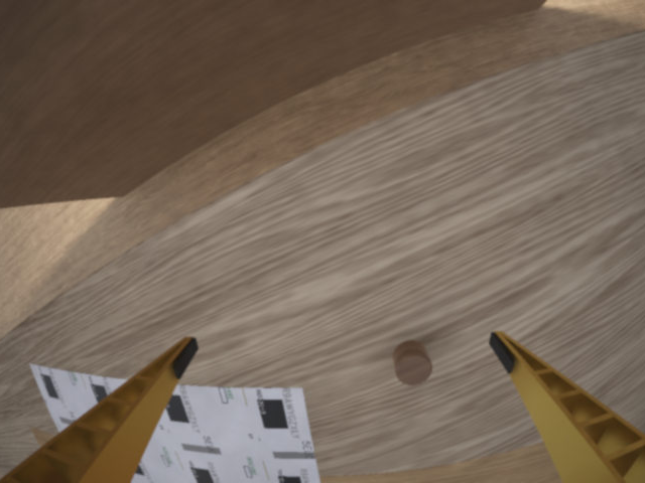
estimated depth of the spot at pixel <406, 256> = 7.8 inches
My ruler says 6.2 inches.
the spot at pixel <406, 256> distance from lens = 6.2 inches
